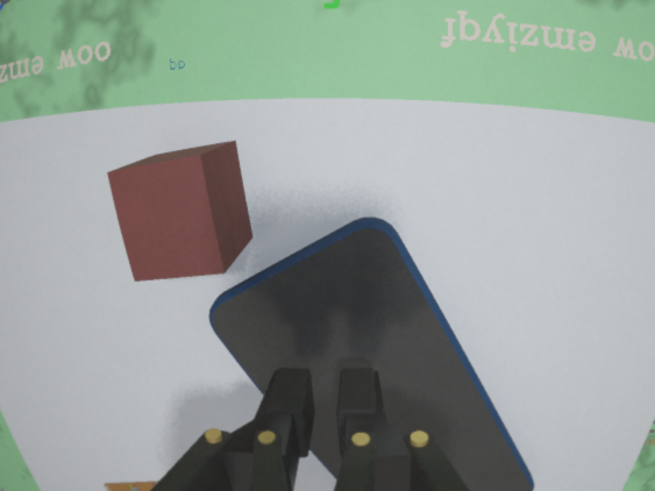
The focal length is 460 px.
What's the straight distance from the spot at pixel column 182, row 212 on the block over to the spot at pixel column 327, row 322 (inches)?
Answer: roughly 2.6 inches
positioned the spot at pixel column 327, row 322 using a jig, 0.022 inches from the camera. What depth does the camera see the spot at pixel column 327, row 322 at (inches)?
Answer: 0.022 inches can't be right. It looks like about 6.4 inches.
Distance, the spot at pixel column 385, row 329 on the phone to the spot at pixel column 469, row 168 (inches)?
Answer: roughly 2.5 inches
